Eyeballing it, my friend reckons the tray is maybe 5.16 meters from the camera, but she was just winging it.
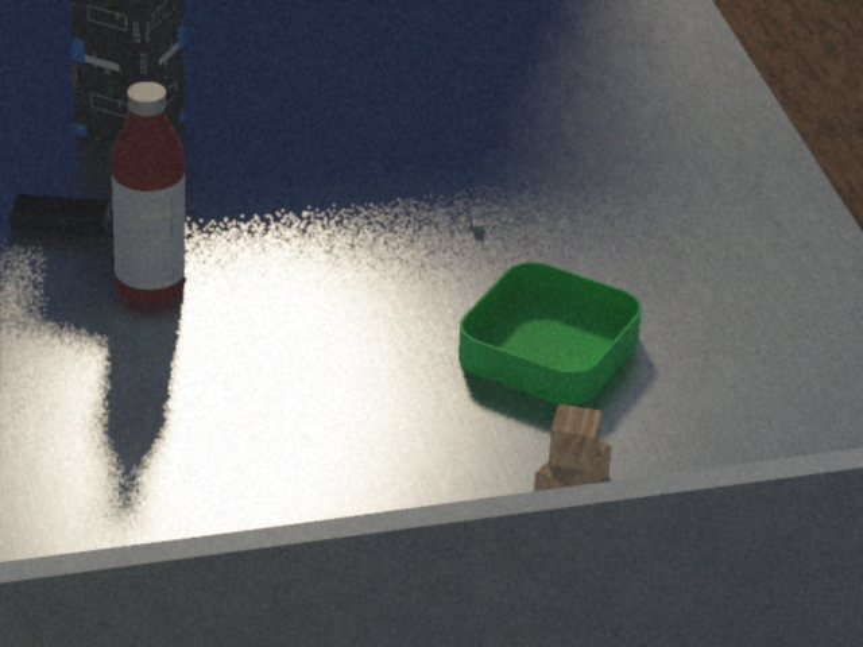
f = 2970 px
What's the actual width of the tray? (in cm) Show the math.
Distance ~ 239.2 cm
Edge pixels: (472, 306), (624, 358)
Apparent size = sqrt((624 - 472)**2 + (358 - 306)**2) = 161 px
Actual size = distance * apparent size / focal length = 239.2 * 161 / 2970 = 13.0 cm
